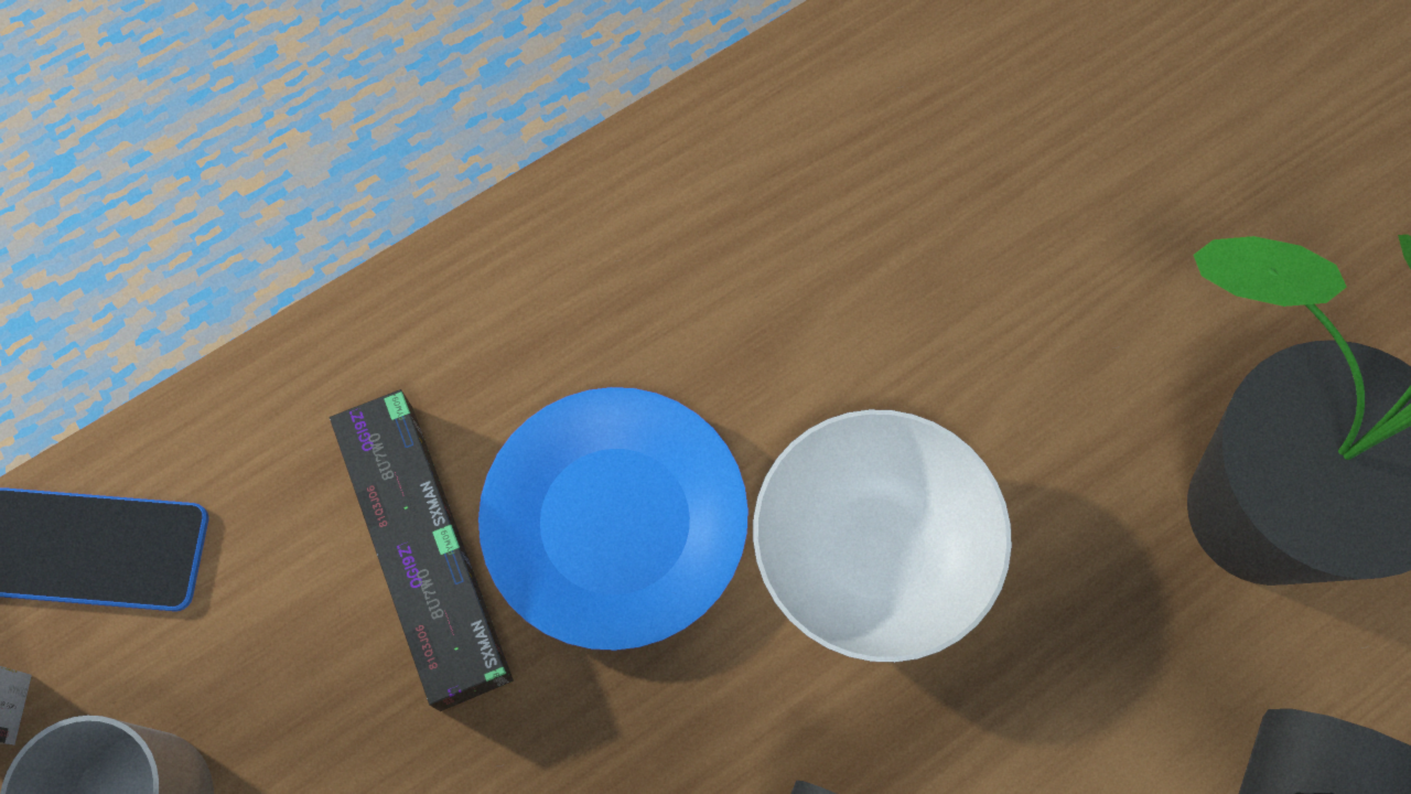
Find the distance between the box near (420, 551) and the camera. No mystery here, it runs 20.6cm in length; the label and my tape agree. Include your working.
Actual size = 20.6 cm (given)
Endpoints: (364, 403), (473, 697)
Size in pixels = √((473 − 364)² + (697 − 403)²) = 314 px
Focal length ≈ 1380 px
Depth = focal length × actual size ÷ size in pixels = 1380 × 20.6 ÷ 314 = 90.5 cm
